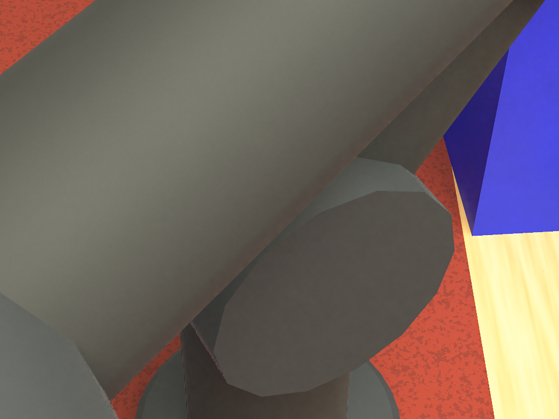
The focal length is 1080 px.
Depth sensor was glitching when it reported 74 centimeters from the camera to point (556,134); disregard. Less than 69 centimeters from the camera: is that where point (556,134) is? Yes.
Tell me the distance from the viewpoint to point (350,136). 26.3 centimeters or so.
